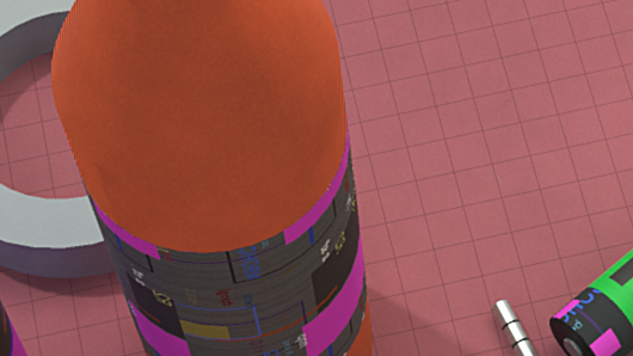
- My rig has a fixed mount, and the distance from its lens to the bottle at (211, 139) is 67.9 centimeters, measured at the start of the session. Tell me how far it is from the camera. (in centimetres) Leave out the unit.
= 67.9
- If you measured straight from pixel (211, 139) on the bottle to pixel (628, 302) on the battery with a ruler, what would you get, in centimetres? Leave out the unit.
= 27.1
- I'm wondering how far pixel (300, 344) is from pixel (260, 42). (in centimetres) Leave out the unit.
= 18.4
